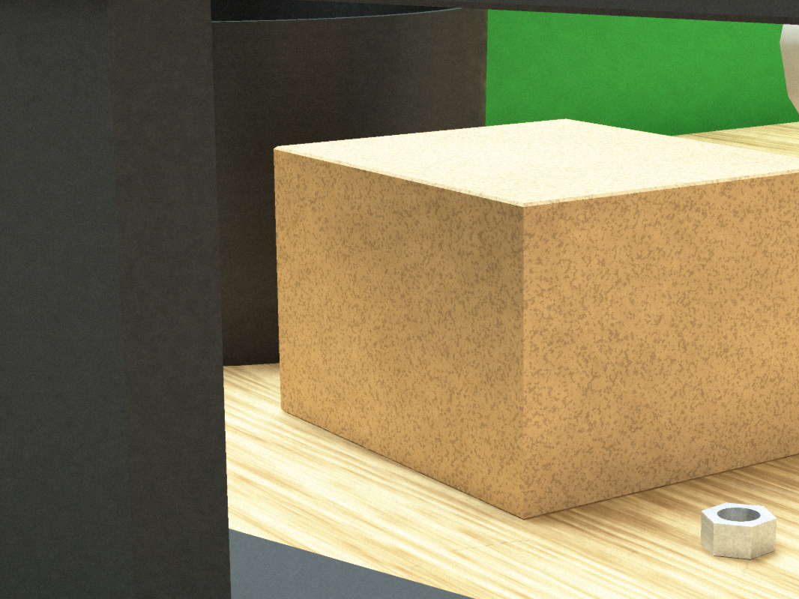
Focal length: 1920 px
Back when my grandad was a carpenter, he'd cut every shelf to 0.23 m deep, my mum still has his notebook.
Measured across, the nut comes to 0.018 m.
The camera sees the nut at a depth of 0.462 m.
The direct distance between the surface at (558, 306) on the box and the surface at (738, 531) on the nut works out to 0.072 m.
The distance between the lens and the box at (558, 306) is 0.485 m.
